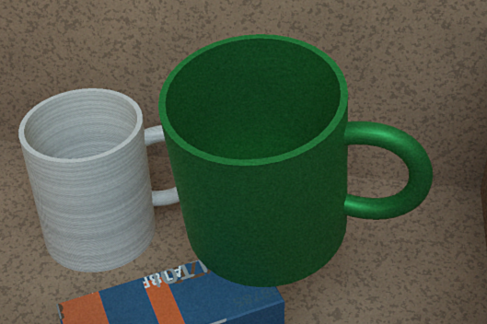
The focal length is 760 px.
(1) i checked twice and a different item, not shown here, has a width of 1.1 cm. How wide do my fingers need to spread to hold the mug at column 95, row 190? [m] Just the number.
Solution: 0.068
